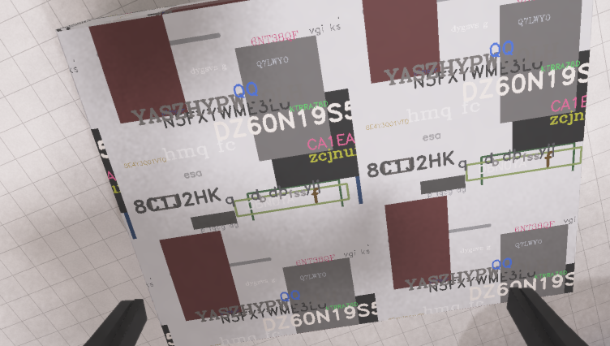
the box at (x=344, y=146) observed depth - 8.1 in
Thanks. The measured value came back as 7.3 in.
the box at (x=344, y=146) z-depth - 7.3 in
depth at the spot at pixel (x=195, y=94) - 6.9 in
